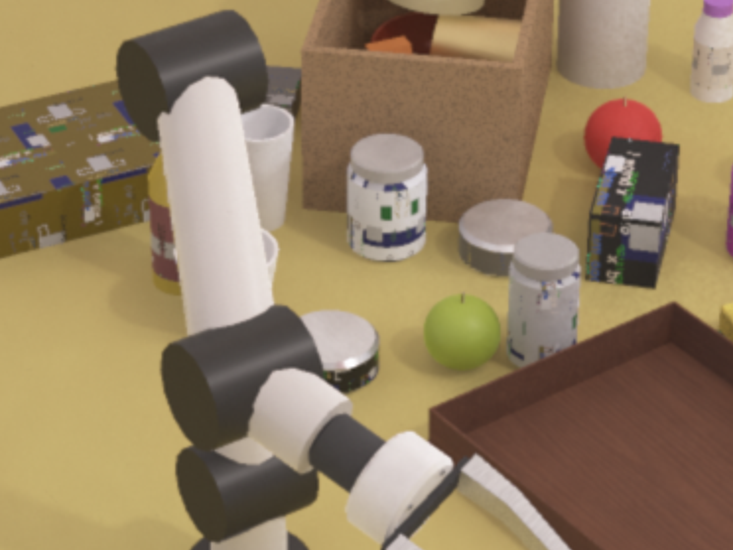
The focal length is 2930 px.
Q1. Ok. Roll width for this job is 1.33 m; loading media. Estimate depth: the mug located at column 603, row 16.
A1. around 2.87 m

